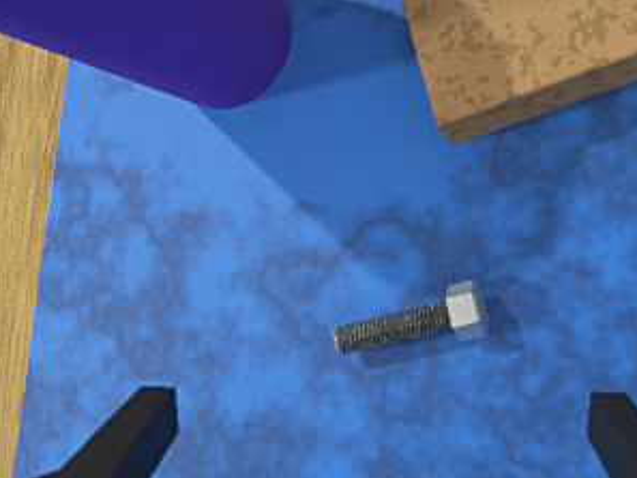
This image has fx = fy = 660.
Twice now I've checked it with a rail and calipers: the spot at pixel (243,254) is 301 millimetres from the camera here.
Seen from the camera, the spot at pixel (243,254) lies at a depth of 301 millimetres.
